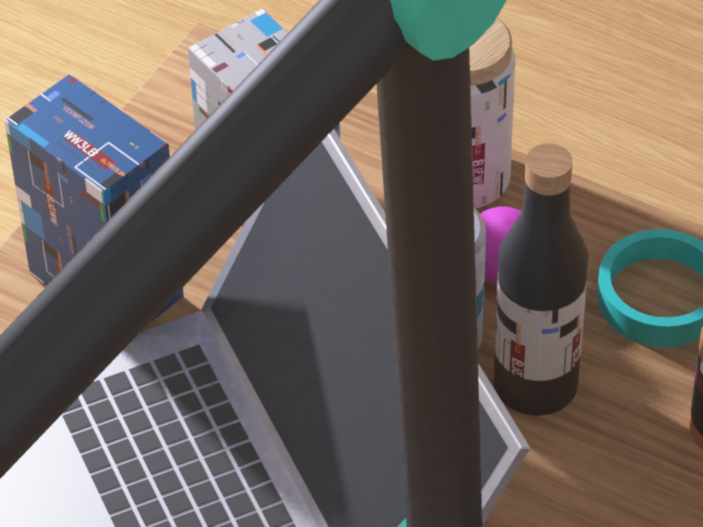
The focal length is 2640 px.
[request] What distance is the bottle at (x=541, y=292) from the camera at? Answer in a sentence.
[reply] The depth of the bottle at (x=541, y=292) is 1.75 m.
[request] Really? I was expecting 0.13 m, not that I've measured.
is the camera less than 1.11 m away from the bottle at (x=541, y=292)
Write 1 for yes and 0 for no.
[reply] 0
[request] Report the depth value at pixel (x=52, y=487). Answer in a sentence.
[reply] The scene depth at pixel (x=52, y=487) is 1.8 m.
